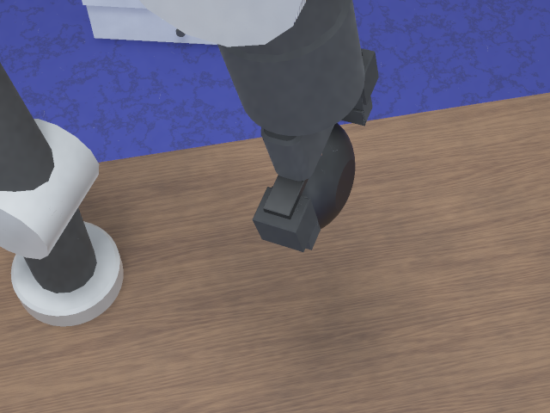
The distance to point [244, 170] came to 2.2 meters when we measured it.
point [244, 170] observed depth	2.2 meters.
